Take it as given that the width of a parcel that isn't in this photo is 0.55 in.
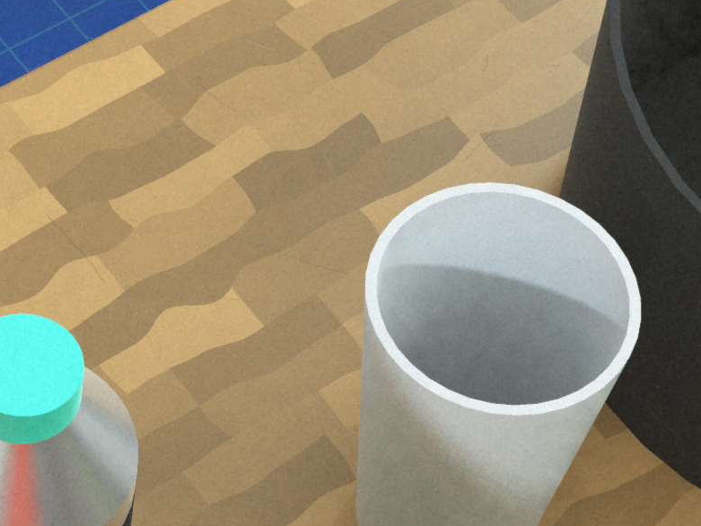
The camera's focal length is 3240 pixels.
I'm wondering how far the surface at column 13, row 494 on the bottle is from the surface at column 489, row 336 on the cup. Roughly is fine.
7 in.
